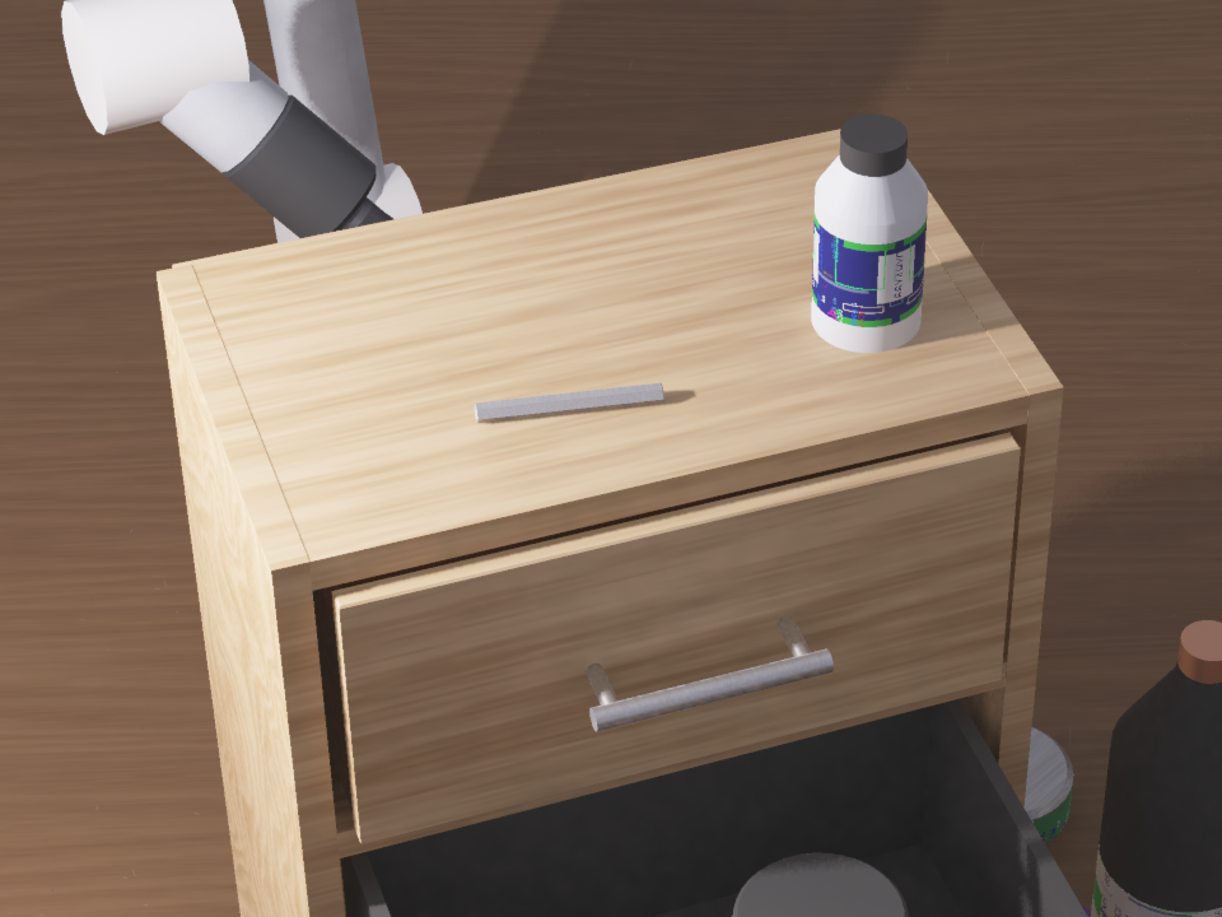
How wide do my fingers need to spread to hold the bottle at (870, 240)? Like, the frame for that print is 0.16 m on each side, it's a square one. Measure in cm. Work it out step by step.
Distance ≈ 149.9 cm
Edges: (813, 231), (924, 235)
Size in the image = sqrt((924 - 813)^2 + (235 - 231)^2) = 111 px
Focal length ≈ 3340 px
Real size = distance * size in the image / focal length = 149.9 * 111 / 3340 = 5.0 cm
